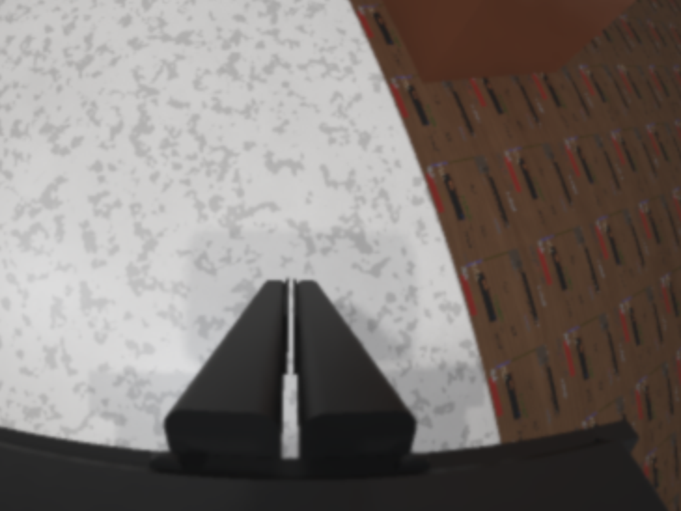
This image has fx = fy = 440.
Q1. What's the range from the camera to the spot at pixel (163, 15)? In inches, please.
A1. 5.9

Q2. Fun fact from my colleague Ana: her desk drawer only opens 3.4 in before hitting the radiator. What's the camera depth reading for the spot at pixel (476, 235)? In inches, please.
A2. 45.7

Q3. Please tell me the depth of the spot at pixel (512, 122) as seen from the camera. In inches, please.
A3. 50.2

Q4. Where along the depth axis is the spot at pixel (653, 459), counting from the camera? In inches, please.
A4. 47.1

